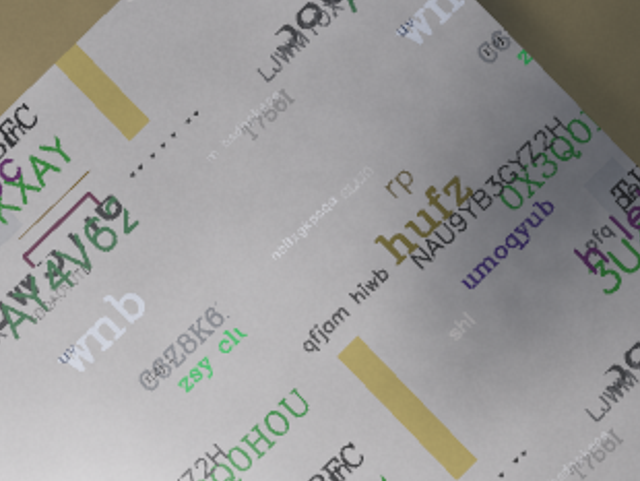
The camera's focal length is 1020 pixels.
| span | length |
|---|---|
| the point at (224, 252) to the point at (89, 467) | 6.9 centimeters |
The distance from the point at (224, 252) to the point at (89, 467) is 6.9 centimeters.
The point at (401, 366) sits 27.7 centimeters from the camera.
